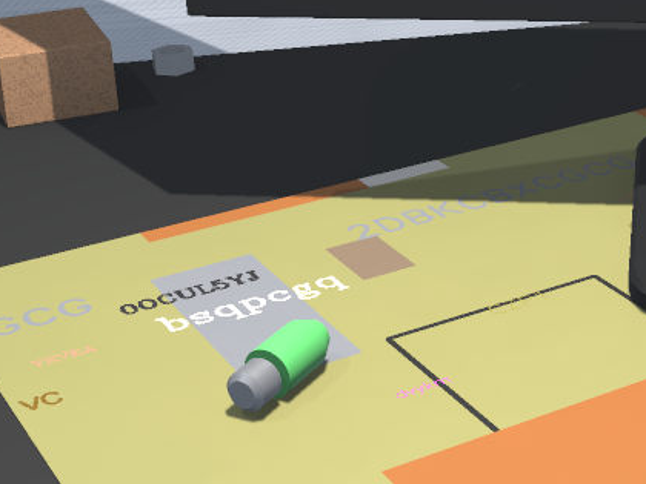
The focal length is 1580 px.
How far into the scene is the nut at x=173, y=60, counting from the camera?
Roughly 802 millimeters.

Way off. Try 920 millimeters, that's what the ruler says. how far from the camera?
920 millimeters.

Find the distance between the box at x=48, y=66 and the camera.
The camera is 853 millimeters from the box at x=48, y=66.

